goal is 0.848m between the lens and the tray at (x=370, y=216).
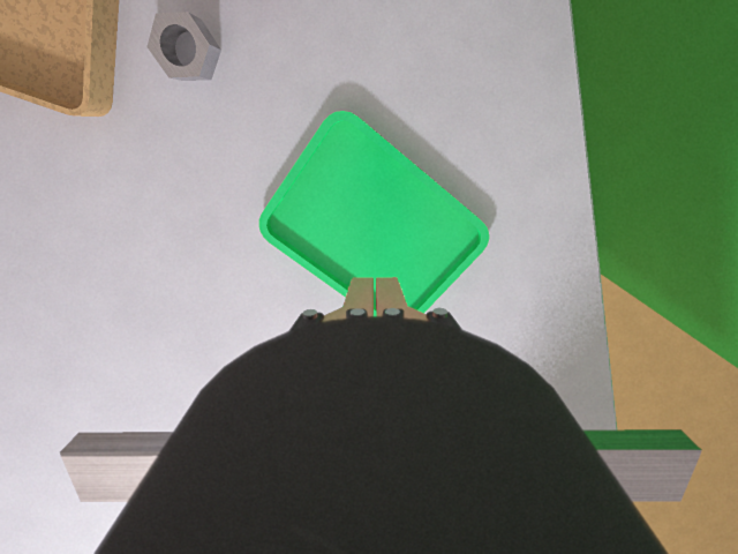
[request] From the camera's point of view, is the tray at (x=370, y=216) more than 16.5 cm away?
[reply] Yep
